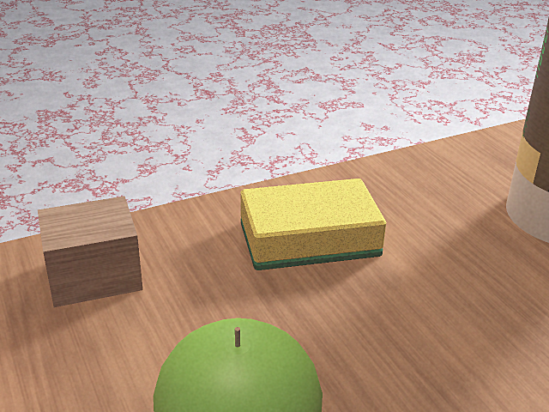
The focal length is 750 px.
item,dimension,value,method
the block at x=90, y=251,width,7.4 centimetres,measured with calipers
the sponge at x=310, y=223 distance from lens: 66.2 centimetres
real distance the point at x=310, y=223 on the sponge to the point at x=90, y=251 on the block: 19.1 centimetres
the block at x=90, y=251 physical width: 7.4 centimetres
